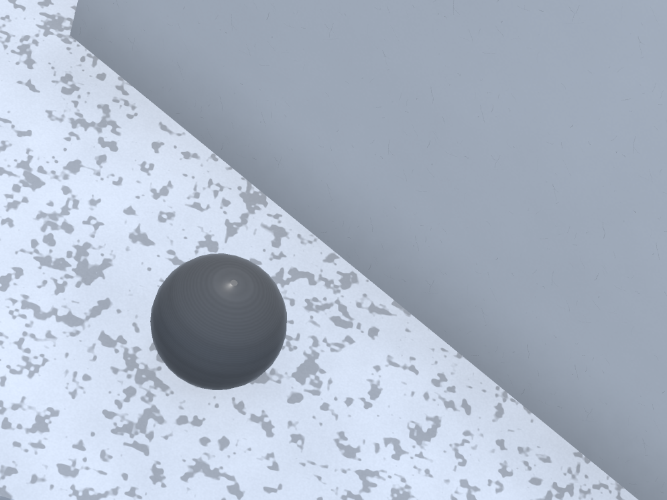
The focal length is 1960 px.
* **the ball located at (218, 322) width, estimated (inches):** 1.5
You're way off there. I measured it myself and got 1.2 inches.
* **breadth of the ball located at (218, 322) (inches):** 1.2
